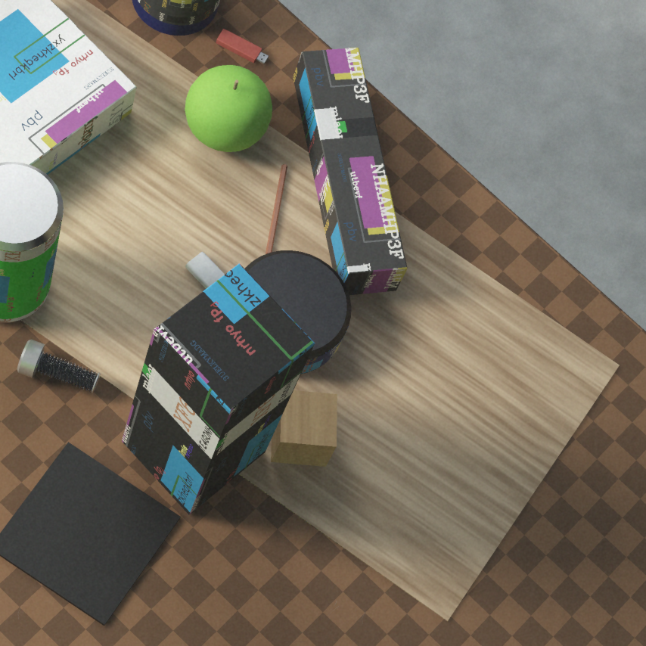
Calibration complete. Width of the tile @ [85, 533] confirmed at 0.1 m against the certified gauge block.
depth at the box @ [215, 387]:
1.4 m
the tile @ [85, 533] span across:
0.1 m
